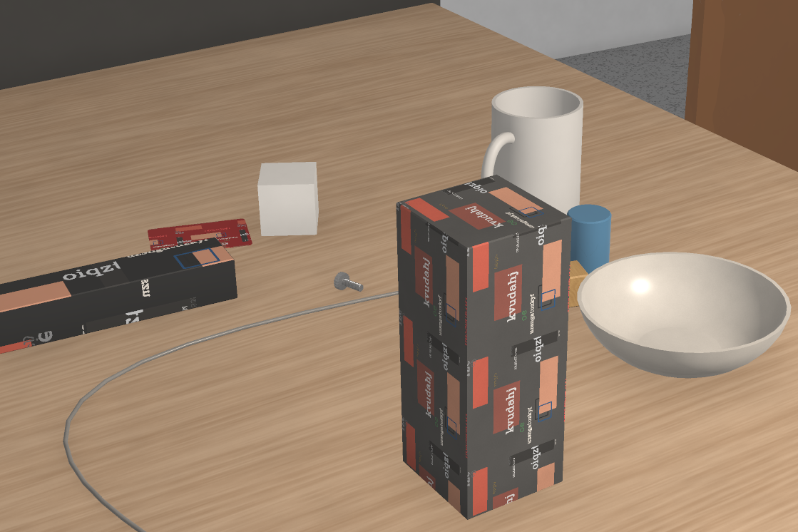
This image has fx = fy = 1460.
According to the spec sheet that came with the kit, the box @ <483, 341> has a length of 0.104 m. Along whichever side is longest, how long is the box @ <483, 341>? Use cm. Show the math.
Physical size = 10.4 cm (as stated)
So the length is 10.4 cm.
